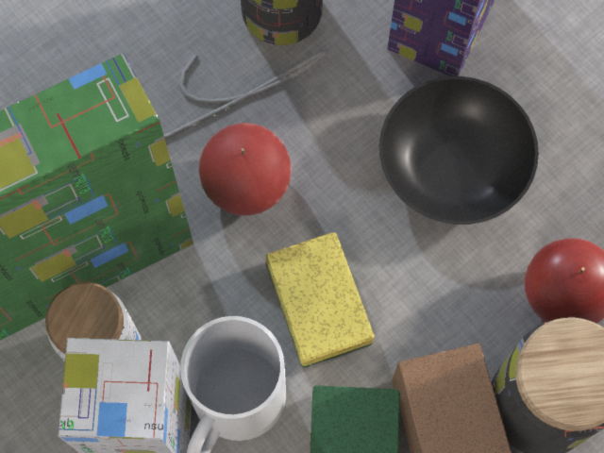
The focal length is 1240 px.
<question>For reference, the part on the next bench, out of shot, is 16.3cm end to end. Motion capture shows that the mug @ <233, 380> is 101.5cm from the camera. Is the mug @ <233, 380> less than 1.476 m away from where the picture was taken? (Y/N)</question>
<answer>Y</answer>
